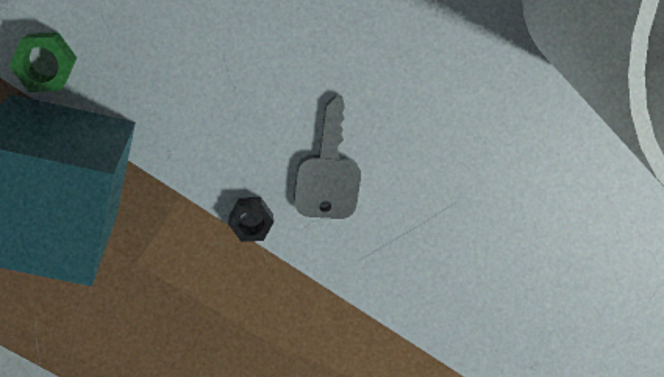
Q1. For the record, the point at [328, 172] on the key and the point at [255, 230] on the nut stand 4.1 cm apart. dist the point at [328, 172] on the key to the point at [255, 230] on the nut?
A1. 4.1 cm

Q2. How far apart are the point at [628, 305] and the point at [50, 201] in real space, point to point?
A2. 26.7 cm

